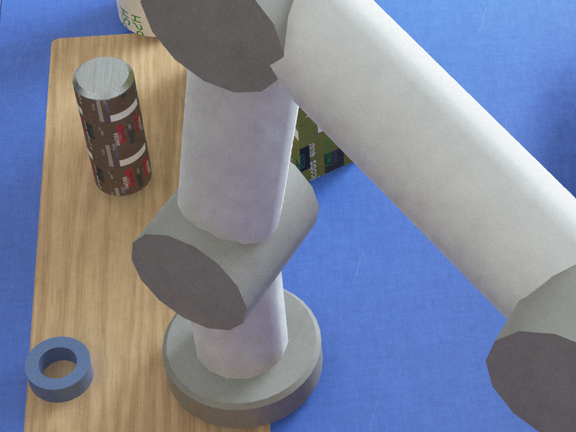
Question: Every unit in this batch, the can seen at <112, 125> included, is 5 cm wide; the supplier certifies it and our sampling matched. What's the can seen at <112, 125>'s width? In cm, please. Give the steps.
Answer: Physical size = 5.0 cm (given)
So the width is 5.0 cm.
